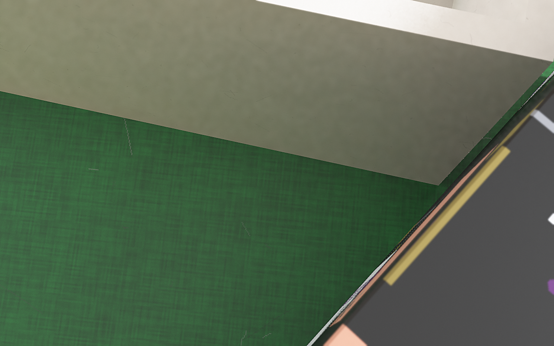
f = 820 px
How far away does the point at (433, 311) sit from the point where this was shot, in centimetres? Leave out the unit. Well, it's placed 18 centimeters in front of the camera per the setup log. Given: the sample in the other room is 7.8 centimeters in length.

18

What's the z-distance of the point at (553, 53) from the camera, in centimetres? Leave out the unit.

22.4

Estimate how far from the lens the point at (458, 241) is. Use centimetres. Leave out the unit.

18.3

